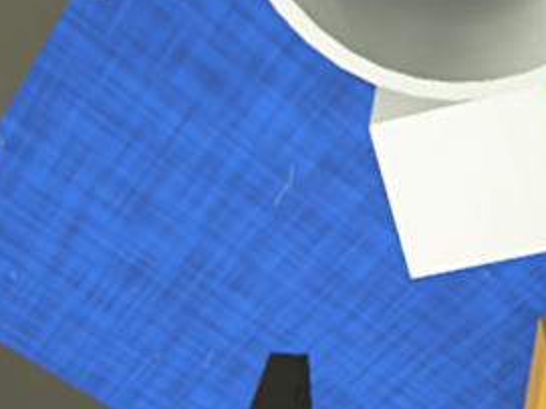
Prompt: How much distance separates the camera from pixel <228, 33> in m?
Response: approx. 0.23 meters

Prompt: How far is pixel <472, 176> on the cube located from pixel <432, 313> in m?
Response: approx. 0.086 meters

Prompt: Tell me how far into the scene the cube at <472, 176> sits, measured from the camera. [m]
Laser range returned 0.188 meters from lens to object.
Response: 0.188 meters

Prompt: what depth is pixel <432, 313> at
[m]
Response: approx. 0.26 meters

